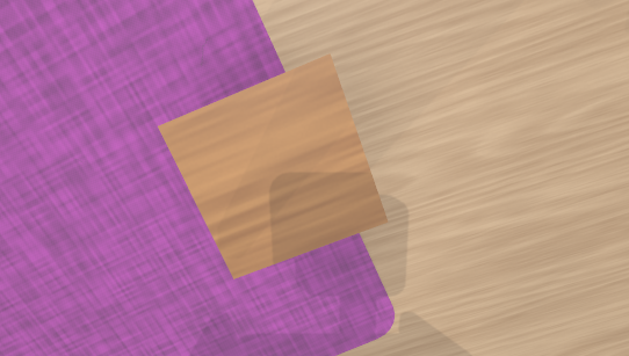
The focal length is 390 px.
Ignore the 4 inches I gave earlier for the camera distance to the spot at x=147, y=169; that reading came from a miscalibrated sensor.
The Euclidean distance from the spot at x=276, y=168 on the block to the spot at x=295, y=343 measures 4 inches.
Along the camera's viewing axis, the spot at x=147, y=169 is 6 inches out.
